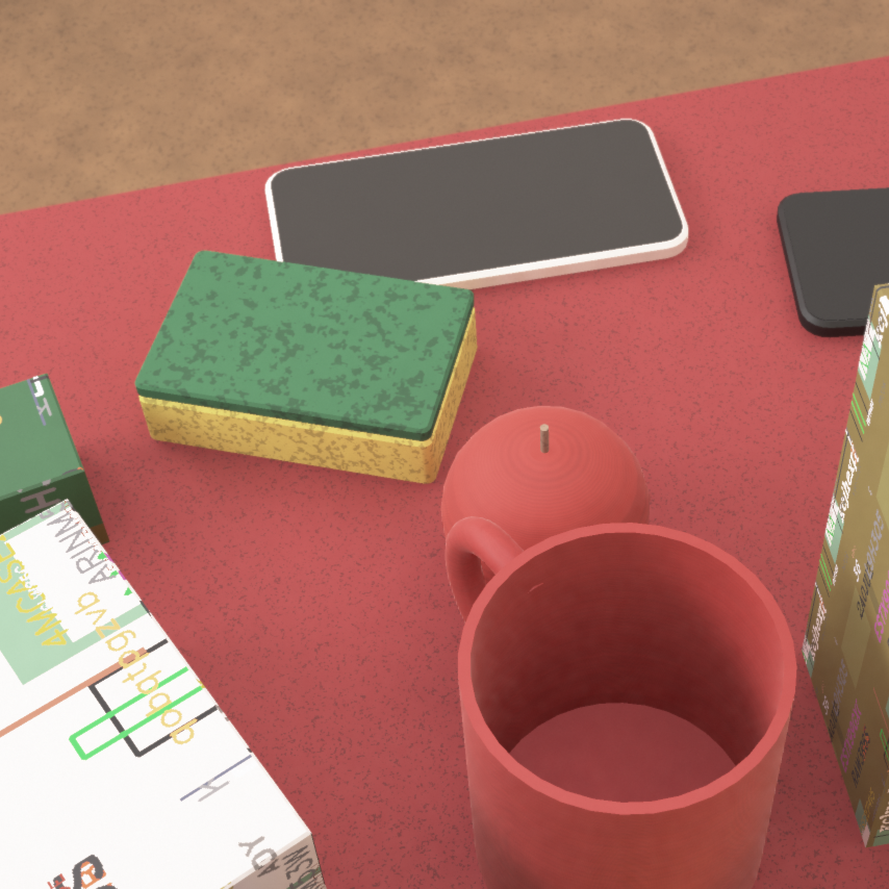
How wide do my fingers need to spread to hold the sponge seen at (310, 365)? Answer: 2.7 inches.
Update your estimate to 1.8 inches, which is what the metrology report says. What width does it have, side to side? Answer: 1.8 inches.
